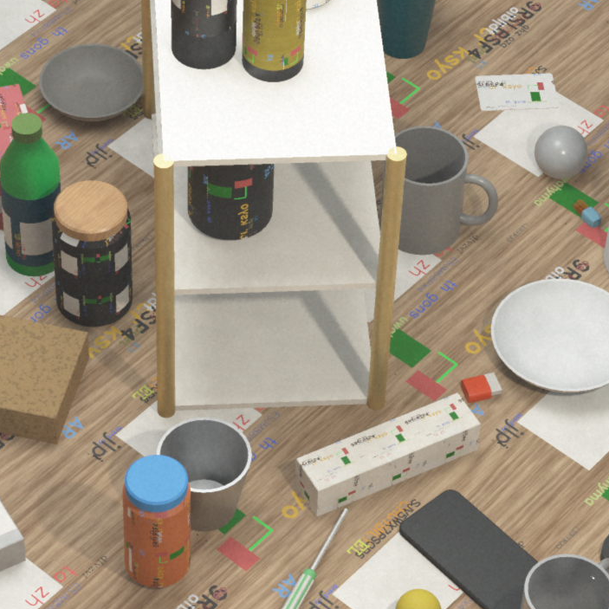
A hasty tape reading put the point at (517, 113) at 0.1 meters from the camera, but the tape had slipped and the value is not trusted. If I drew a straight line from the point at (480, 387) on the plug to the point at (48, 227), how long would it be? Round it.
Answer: 0.5 meters
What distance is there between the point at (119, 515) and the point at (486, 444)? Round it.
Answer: 0.4 meters
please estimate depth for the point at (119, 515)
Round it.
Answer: 2.5 meters
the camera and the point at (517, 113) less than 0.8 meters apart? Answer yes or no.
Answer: no
